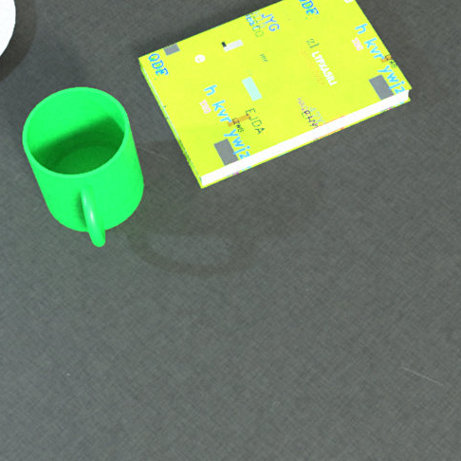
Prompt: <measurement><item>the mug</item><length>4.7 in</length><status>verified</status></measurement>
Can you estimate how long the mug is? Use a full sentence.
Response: The true length of the mug, not its pixel size, is 4.7 in.

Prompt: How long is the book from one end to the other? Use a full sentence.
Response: The true length of the book, not its pixel size, is 7.9 in.

